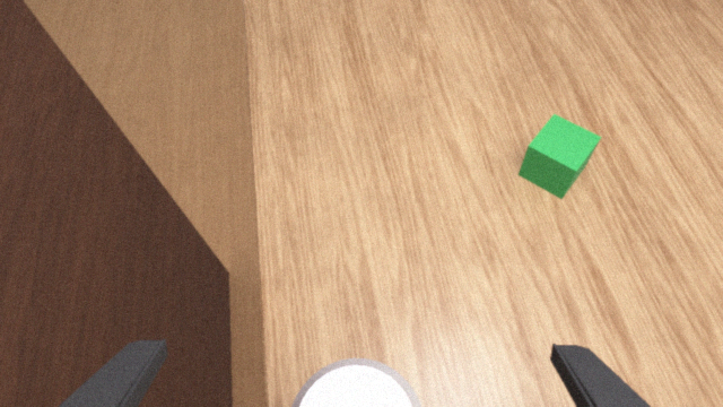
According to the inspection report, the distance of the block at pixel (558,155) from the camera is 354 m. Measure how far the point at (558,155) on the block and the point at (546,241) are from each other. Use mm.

63 mm

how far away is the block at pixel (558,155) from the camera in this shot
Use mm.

354 m can't be right. It looks like about 354 mm.

